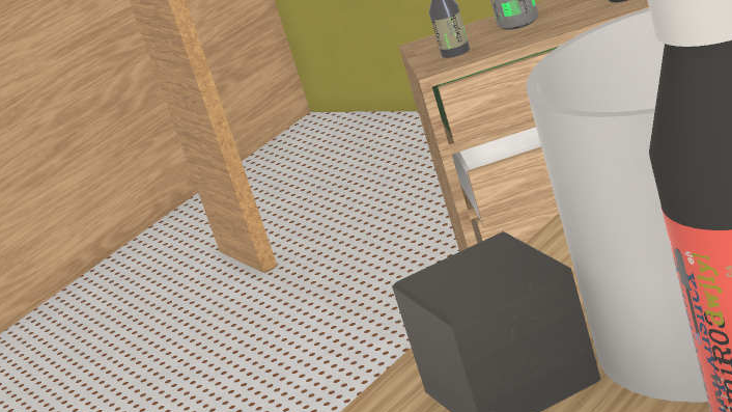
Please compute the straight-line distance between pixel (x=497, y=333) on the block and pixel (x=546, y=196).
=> 2357 mm
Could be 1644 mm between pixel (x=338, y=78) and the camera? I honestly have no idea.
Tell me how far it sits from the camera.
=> 4709 mm
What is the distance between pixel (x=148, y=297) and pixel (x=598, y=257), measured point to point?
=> 3547 mm
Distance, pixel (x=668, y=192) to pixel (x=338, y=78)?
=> 4320 mm
